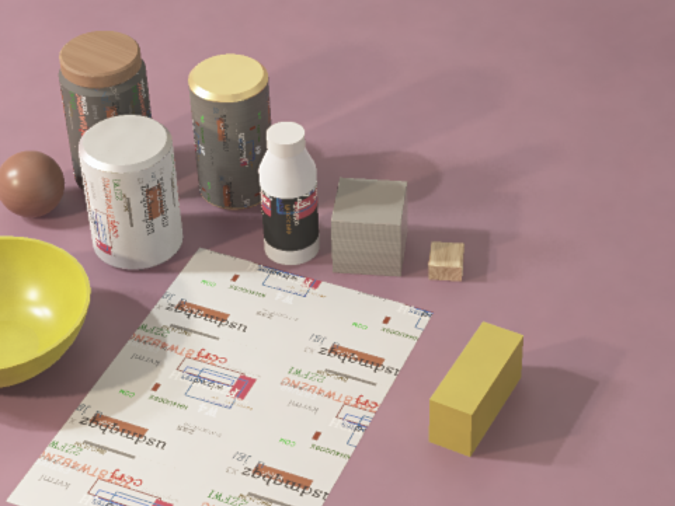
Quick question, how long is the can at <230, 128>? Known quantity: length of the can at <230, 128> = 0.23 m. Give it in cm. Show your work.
Actual size ~ 23.0 cm (from the question)
There's nothing to calculate: the length is 23.0 cm.
